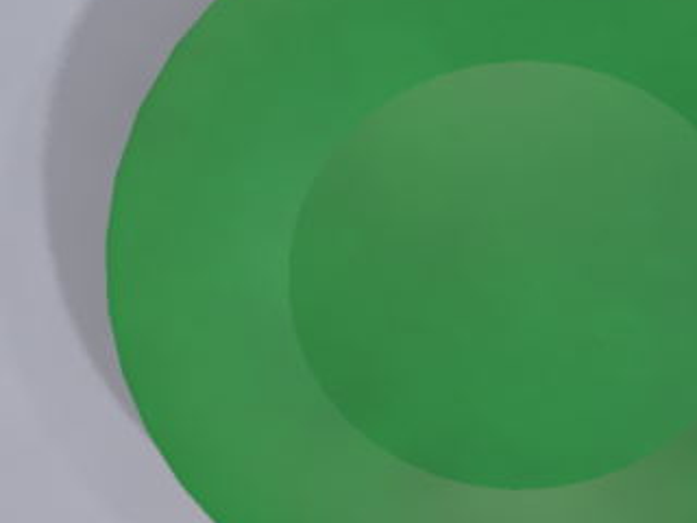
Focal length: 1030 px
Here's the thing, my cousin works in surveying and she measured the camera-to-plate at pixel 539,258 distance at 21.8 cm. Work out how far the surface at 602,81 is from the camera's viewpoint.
20.3 cm
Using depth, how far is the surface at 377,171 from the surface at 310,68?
2.6 cm
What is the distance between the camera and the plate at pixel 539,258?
21.8 cm
